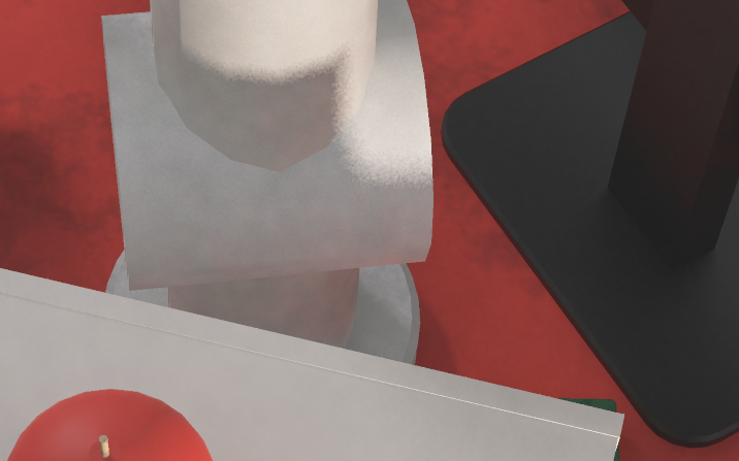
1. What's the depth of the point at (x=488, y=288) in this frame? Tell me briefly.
Depth: 44.2 inches.
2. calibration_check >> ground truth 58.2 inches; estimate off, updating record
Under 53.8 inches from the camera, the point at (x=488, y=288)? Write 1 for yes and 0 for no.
0
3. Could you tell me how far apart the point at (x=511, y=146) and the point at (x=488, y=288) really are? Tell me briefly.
3.9 inches
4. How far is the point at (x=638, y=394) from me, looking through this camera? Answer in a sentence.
That's 56.3 inches.
